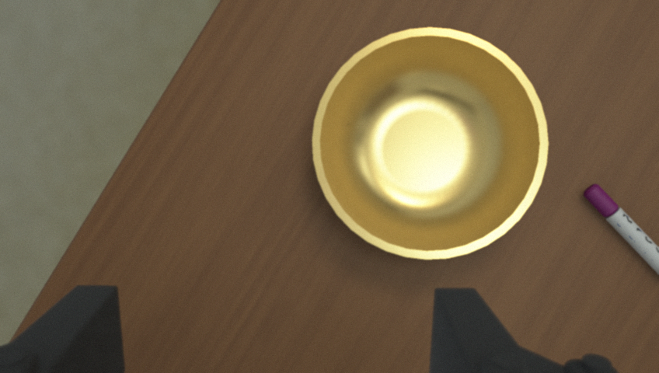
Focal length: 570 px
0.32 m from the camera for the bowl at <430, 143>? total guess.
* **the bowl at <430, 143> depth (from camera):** 0.24 m
